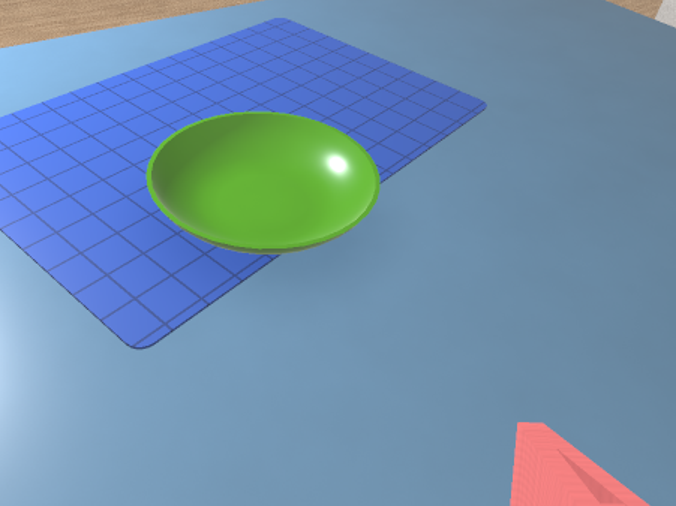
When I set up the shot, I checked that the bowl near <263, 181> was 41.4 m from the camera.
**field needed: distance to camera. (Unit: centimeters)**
About 41.4 cm, going by the photo. Is 41.4 m a typo?

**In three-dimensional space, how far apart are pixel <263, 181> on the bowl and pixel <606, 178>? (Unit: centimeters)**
26.1 cm

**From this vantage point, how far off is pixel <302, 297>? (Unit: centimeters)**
34.8 cm

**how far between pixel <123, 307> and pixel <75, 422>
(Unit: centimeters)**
6.9 cm

